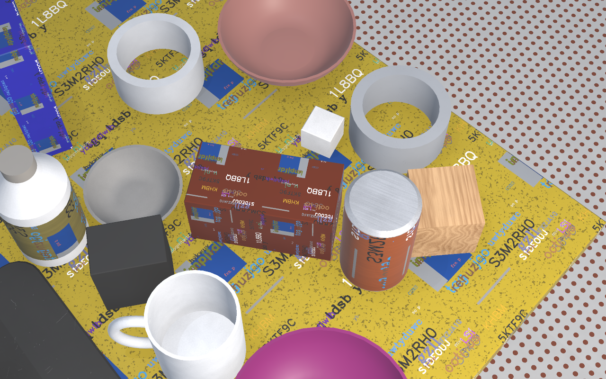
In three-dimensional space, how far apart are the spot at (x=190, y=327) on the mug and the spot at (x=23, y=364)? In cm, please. 15.1
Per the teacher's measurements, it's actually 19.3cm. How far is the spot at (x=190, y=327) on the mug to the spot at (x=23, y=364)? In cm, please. 19.3
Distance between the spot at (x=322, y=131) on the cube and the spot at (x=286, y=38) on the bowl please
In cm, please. 18.8
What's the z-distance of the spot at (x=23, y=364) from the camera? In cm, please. 107.7
